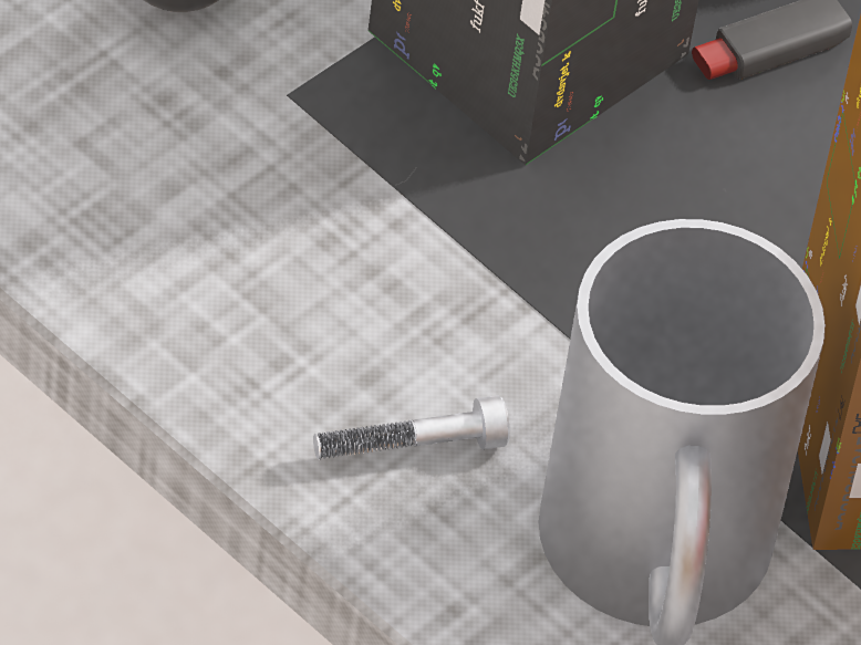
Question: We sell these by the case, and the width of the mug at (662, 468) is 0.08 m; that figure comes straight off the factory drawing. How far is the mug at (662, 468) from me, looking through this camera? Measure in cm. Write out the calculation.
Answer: Actual span = 8.0 cm, as given
Endpoints: (559, 404), (794, 460)
Apparent span = √((794 - 559)² + (460 - 404)²) = 242 px
Focal length ≈ 5380 px
Distance = focal length × actual span / apparent span = 5380 × 8.0 / 242 = 177.9 cm
